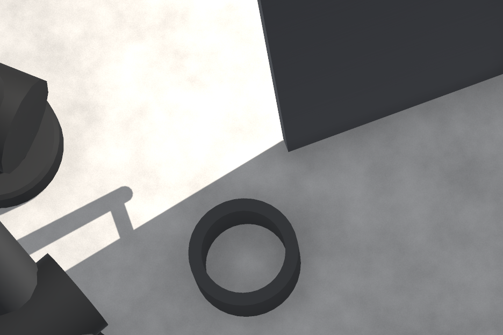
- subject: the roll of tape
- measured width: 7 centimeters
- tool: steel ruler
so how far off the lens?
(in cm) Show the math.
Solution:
Actual size = 7.0 cm, as given
Opposite edges: (191, 270), (298, 244)
Size in pixels = √((298 − 191)² + (270 − 244)²) = 110 px
Focal length ≈ 2160 px
Depth = focal length × actual size ÷ size in pixels = 2160 × 7.0 ÷ 110 = 137.5 cm
